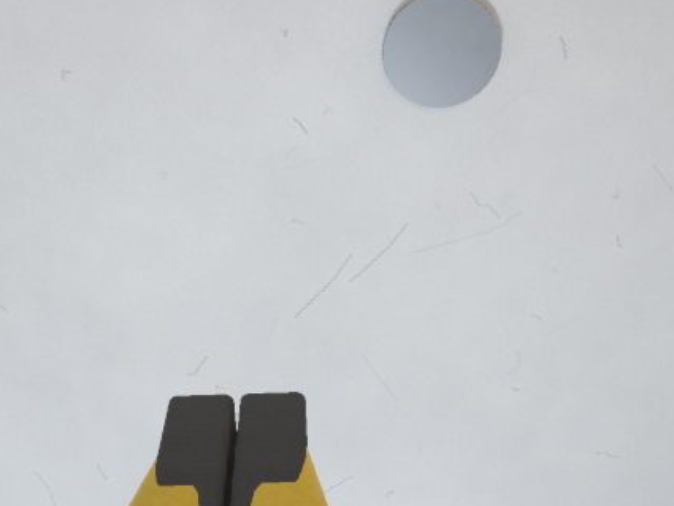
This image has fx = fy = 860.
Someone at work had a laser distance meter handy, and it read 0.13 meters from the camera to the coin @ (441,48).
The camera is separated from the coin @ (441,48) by 0.13 meters.
